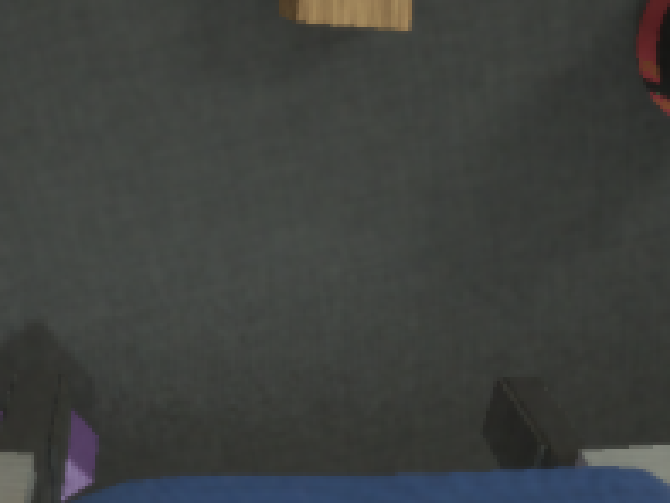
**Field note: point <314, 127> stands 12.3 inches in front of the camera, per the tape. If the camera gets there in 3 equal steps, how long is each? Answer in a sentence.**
That comes to 4.1 inches.

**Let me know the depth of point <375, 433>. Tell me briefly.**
Depth: 14.6 inches.

